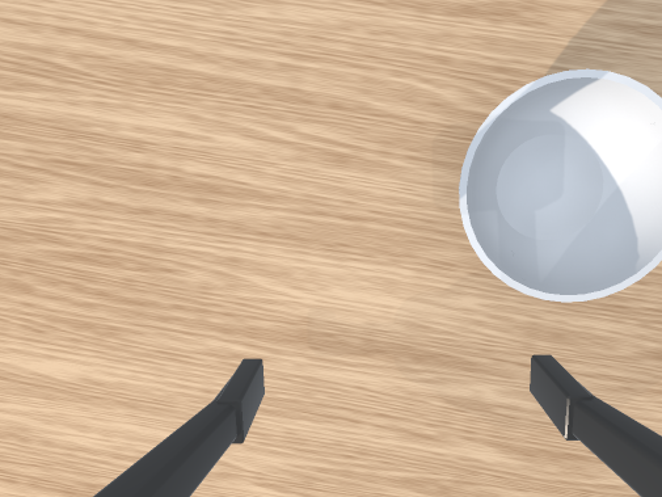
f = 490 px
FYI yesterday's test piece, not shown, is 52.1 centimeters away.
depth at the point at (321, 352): 24.9 centimeters
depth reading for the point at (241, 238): 24.4 centimeters
